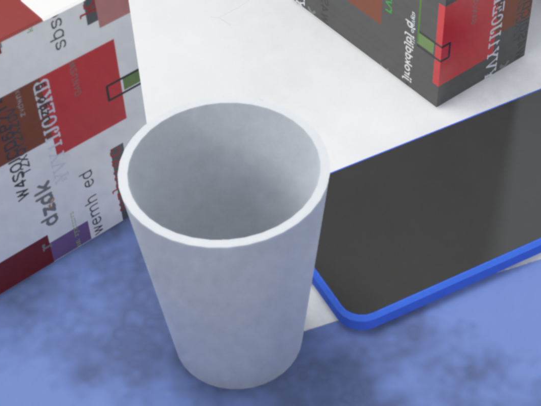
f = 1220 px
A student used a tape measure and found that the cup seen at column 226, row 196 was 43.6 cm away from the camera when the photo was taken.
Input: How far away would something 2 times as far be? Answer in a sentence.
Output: It works out to 87.2 cm.
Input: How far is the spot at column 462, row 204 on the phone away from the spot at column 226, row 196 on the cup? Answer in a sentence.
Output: It comes to 10.4 cm.
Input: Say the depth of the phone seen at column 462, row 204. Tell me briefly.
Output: 48.4 cm from the camera.
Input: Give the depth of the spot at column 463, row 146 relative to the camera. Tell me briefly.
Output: 50.6 cm.
